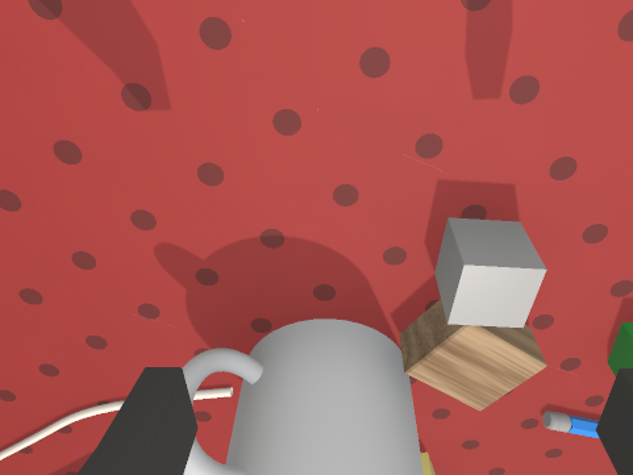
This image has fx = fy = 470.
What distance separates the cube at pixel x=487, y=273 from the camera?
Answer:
171 millimeters
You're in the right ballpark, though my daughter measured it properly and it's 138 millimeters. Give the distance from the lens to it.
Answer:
138 millimeters
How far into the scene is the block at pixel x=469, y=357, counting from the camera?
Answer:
168 millimeters
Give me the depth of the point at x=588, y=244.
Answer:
161 millimeters
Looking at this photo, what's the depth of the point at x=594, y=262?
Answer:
165 millimeters
